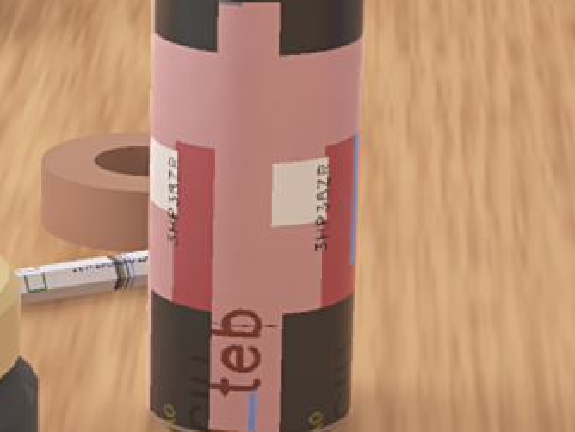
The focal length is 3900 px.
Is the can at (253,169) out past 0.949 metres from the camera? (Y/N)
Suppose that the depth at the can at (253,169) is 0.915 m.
N
